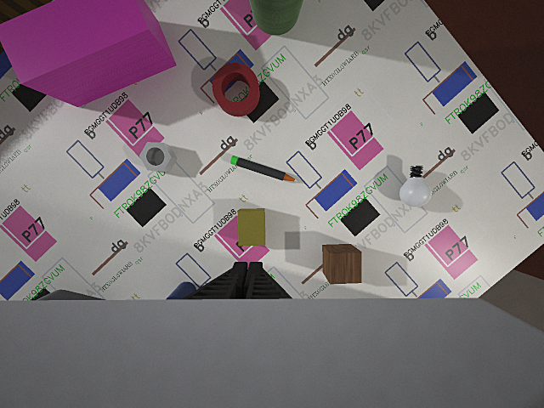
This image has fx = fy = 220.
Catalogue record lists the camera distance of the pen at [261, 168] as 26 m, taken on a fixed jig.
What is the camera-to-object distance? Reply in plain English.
I think there's been a mix-up: it looks like 26 cm, not 26 m.
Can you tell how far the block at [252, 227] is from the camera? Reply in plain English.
The camera is 25.3 cm from the block at [252, 227].
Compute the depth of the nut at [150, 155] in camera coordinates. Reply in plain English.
It's 26 cm away.
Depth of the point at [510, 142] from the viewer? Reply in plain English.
Close to 27 cm.
